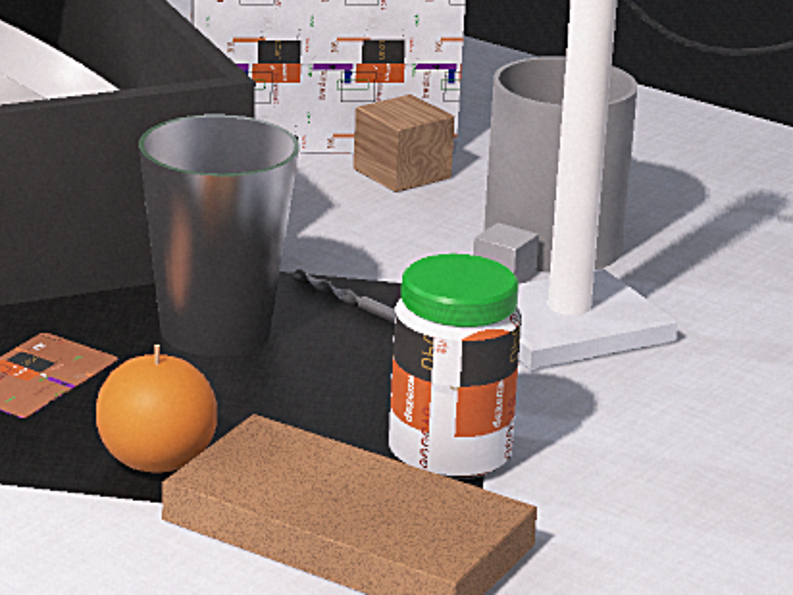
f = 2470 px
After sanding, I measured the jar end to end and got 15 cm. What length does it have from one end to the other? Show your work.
Actual size = 15.0 cm (given)
So the length is 15.0 cm.
